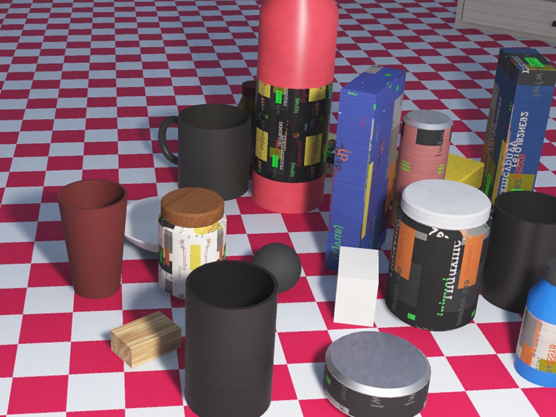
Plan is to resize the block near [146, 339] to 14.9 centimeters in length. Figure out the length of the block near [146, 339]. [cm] 6 cm
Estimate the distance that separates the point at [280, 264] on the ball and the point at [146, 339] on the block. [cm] 16 cm
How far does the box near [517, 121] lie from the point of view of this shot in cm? 94.6 cm
